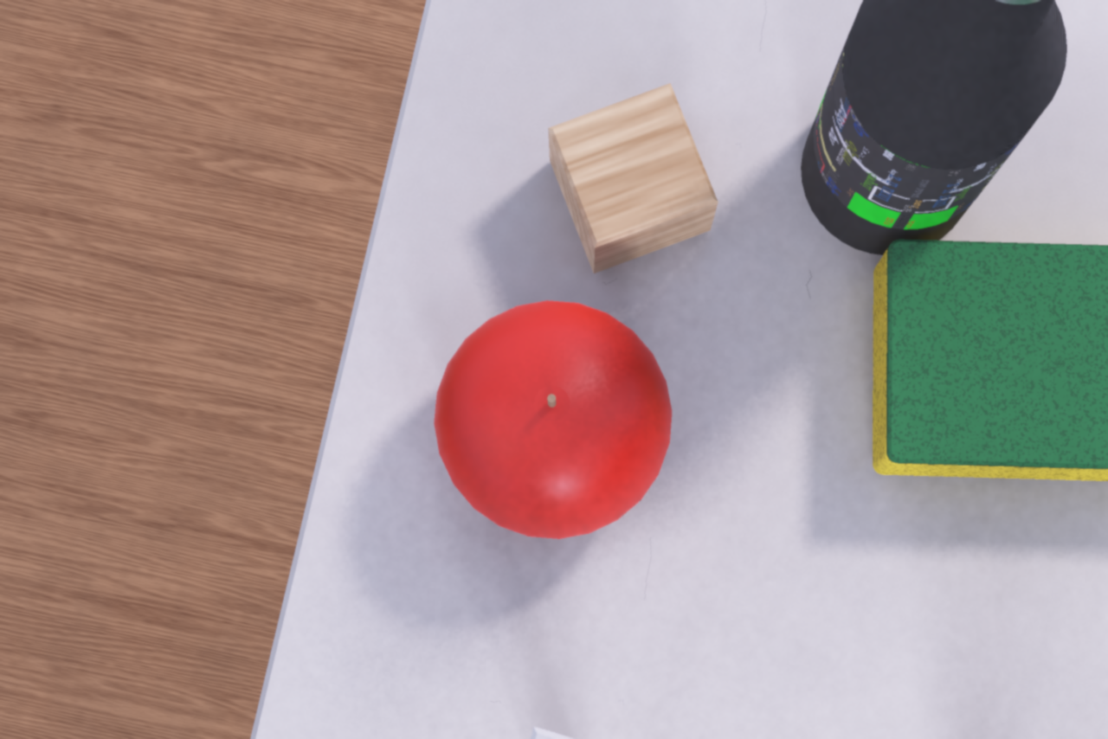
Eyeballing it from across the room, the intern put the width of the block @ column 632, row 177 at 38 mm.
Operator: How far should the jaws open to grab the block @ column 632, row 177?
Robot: 47 mm
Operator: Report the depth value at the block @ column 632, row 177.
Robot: 678 mm
